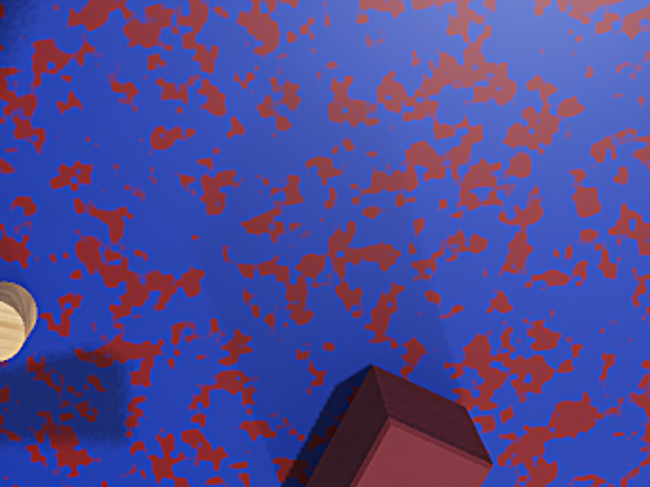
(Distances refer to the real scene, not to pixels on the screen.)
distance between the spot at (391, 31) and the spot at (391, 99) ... 0.9in
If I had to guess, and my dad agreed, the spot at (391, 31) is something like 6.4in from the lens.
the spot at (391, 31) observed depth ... 14.1in
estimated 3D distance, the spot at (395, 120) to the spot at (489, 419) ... 4.7in
